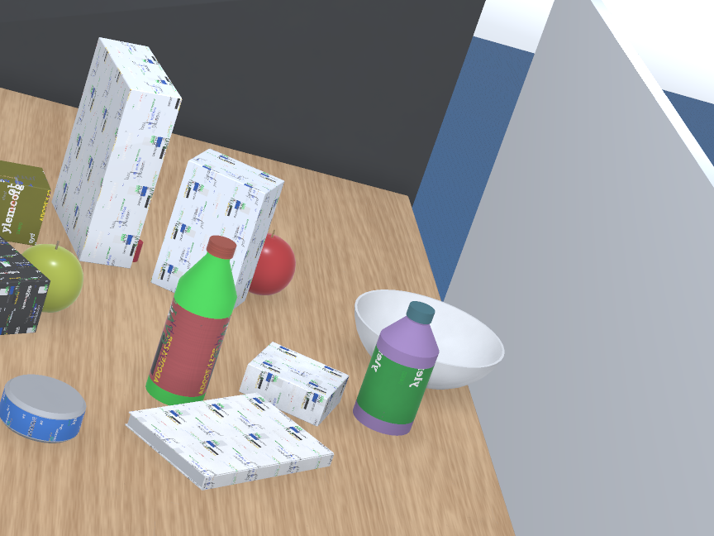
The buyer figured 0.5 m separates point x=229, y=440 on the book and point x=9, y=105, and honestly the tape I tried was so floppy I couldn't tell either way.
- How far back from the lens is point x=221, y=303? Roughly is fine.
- 2.3 m
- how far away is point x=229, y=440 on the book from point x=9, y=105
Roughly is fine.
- 0.9 m
